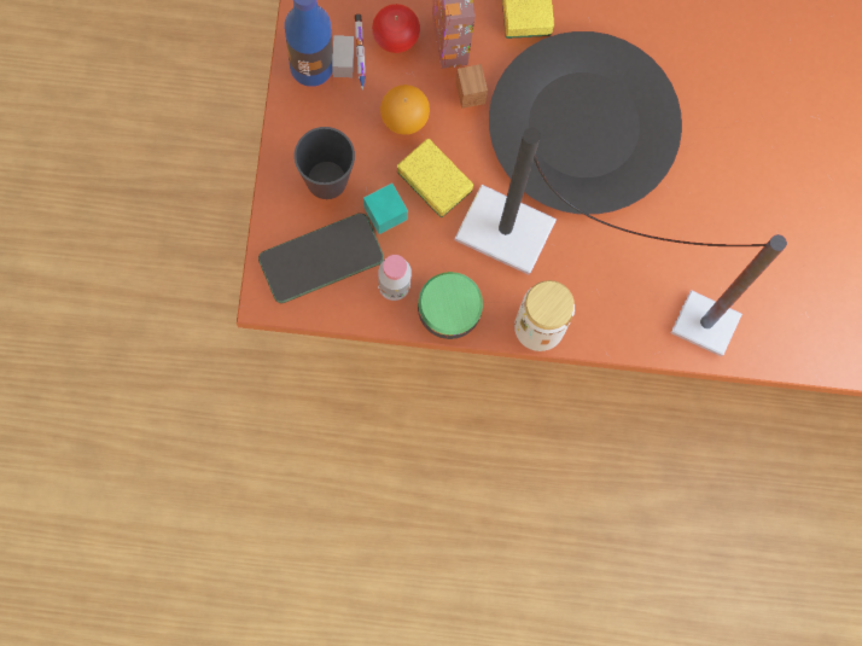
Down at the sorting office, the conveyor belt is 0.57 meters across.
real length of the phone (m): 0.16
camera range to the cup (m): 2.17
